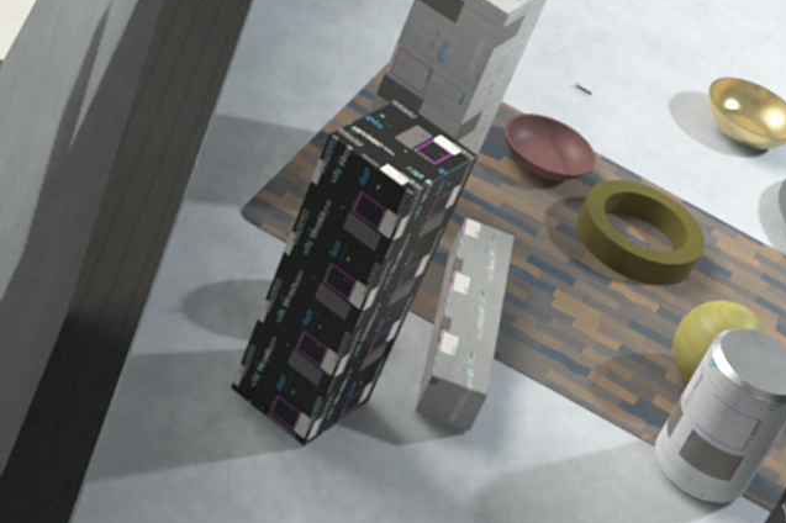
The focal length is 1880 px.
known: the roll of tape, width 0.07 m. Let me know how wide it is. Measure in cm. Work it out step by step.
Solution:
Actual size ~ 7.0 cm, as given
No estimate is needed, so the answer is 7.0 cm.
